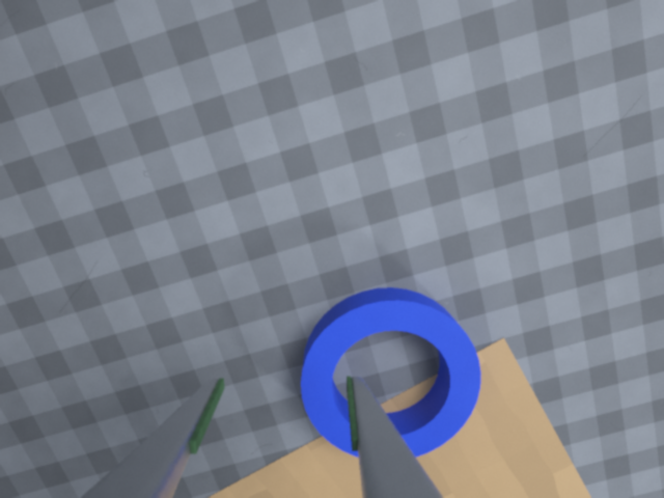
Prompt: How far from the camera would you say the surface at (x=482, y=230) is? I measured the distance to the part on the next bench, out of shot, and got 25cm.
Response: approximately 24.4cm

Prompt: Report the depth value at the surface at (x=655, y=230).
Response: approximately 24.6cm

